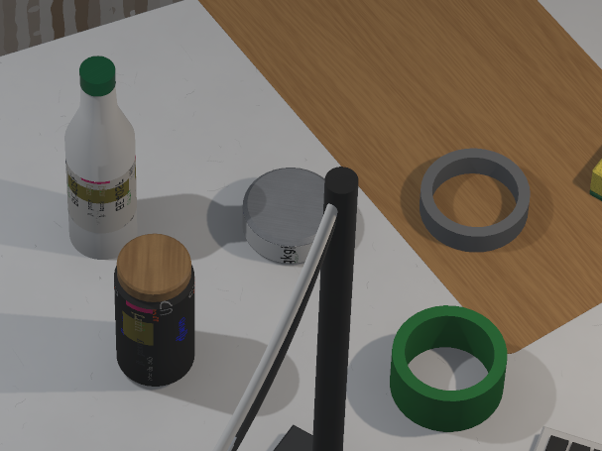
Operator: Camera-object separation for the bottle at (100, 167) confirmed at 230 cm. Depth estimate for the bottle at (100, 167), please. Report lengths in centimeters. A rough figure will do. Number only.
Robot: 230
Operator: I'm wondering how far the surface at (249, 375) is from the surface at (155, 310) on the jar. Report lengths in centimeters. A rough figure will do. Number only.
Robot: 11
